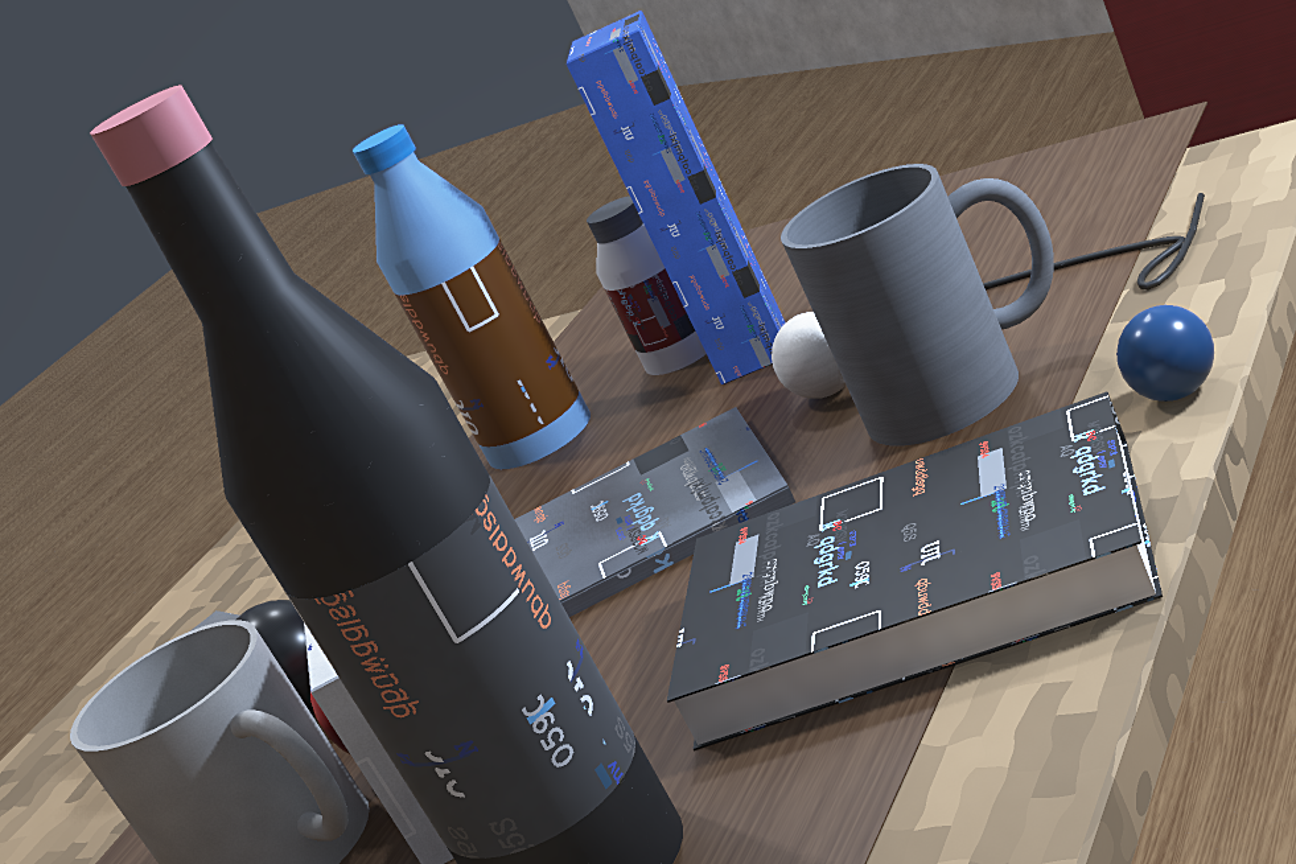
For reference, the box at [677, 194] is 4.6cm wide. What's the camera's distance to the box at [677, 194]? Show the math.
Physical size = 4.6 cm, as given
Edges: (641, 217), (719, 181)
Apparent size = √((719 - 641)² + (217 - 181)²) = 86 px
Focal length ≈ 1940 px
Depth = focal length × physical size / apparent size = 1940 × 4.6 / 86 = 103.8 cm
